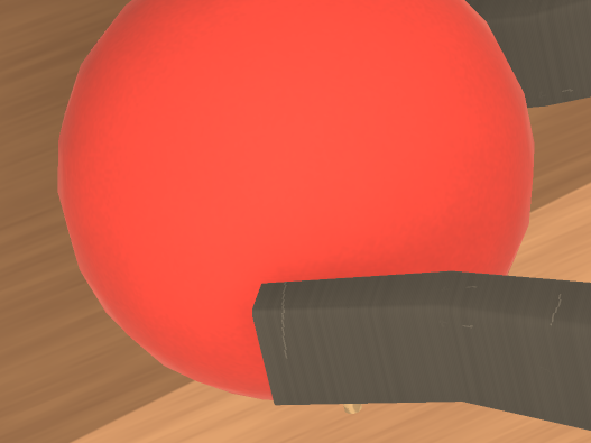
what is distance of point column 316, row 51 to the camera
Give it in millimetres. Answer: The depth is 544 mm.
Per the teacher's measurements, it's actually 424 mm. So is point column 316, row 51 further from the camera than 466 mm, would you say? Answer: No.
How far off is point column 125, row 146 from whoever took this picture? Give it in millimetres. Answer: The camera is 428 mm from point column 125, row 146.
